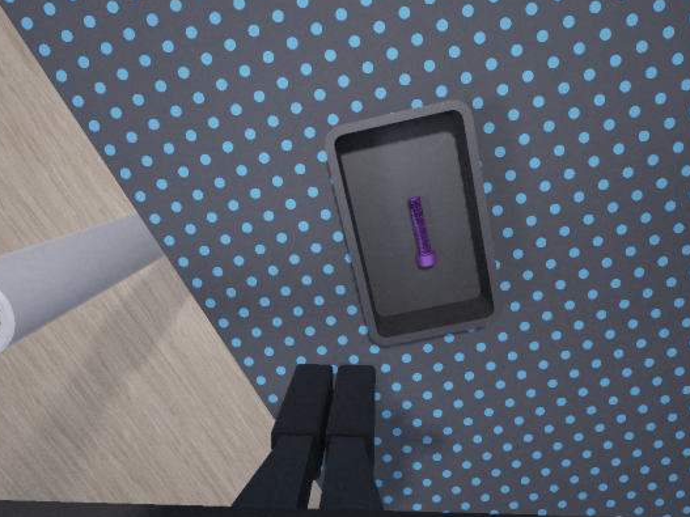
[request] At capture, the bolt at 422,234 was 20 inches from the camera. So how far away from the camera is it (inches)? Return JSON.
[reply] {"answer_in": 20}
